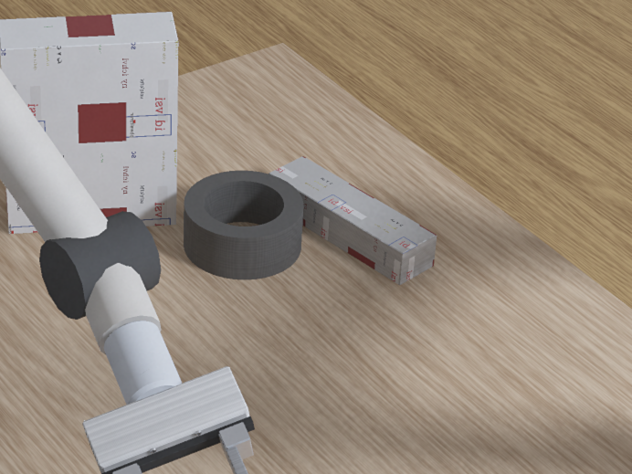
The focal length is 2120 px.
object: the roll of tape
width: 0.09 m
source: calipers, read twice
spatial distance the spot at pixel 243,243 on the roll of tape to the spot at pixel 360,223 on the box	0.1 m.
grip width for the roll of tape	0.09 m.
